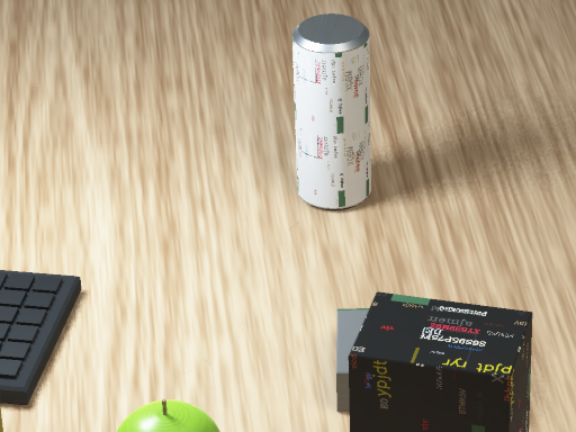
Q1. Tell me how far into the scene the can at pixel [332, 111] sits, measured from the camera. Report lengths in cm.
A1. 165

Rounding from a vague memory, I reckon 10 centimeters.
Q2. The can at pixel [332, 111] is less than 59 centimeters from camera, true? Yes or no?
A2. no

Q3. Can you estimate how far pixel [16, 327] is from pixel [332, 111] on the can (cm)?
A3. 27

